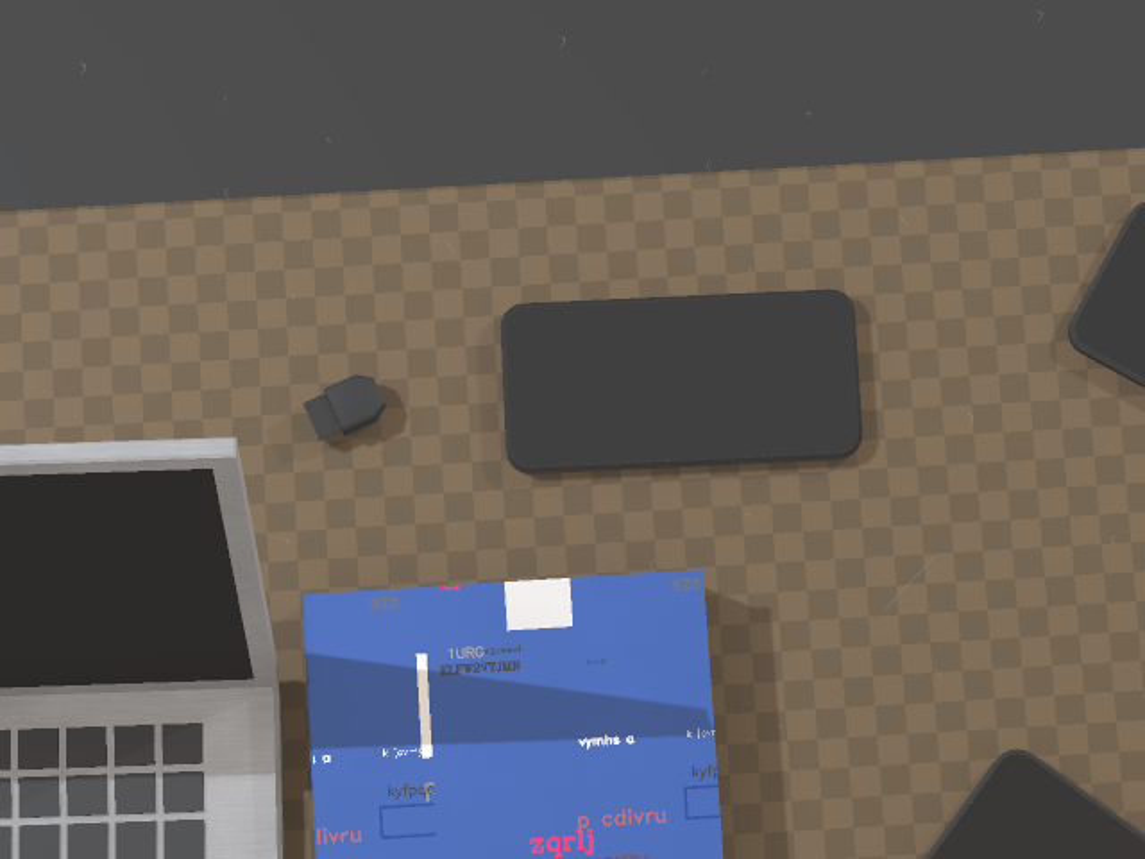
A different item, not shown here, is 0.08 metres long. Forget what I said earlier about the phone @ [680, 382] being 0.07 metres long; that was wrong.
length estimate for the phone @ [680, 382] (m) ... 0.14
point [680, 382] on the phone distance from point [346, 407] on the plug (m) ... 0.14
